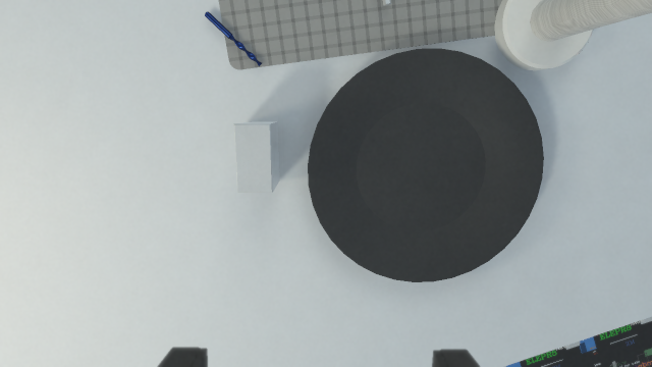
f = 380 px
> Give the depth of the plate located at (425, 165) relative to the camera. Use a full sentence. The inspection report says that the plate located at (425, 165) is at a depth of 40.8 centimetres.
The z-distance from the camera to the plate located at (425, 165) is 40.8 centimetres.
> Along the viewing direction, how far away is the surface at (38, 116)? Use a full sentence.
The surface at (38, 116) sits 39.8 centimetres from the camera.
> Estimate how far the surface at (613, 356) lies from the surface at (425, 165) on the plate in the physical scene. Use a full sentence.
Taking depth into account, the surface at (425, 165) on the plate and the surface at (613, 356) are 120.1 centimetres apart.
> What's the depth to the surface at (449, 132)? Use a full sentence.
Relative to the camera, the surface at (449, 132) sits at a depth of 40.2 centimetres.
